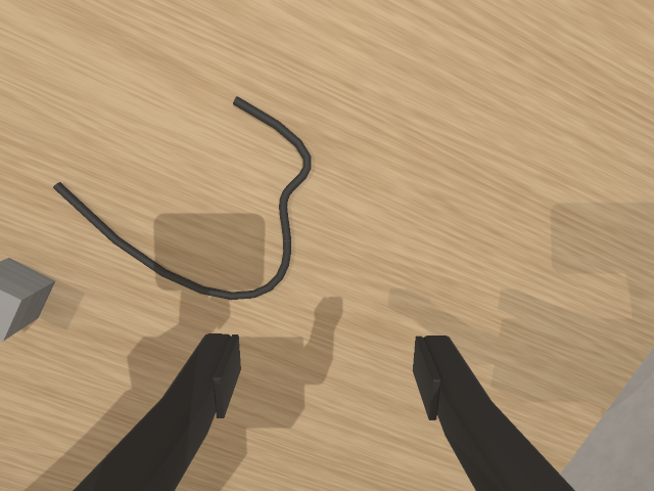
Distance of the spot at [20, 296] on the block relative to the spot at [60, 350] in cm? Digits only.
5.9

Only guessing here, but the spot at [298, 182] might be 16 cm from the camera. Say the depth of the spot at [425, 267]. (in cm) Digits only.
25.9

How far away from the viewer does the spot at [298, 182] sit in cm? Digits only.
23.7

